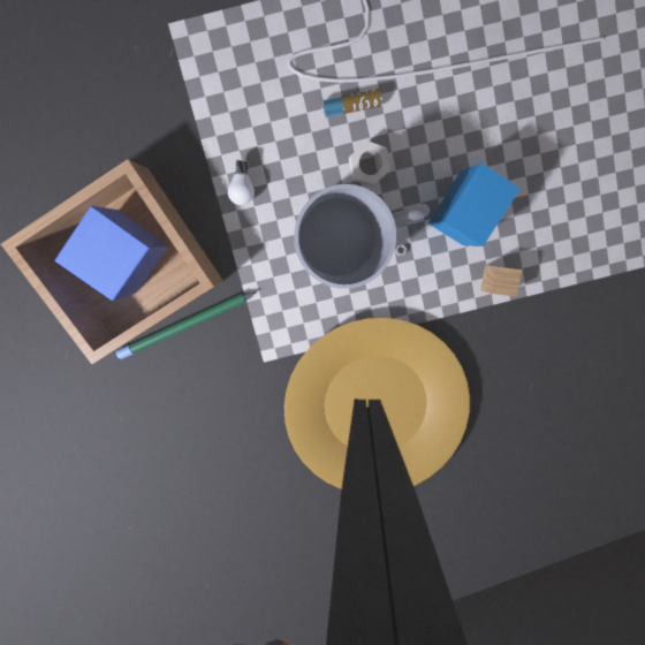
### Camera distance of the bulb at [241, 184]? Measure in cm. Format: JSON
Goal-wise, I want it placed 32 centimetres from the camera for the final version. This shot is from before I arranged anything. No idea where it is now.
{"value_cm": 38.7}

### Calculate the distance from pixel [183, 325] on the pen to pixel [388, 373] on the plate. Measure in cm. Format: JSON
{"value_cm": 20}

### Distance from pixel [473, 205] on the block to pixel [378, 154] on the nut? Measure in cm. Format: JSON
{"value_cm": 9.4}

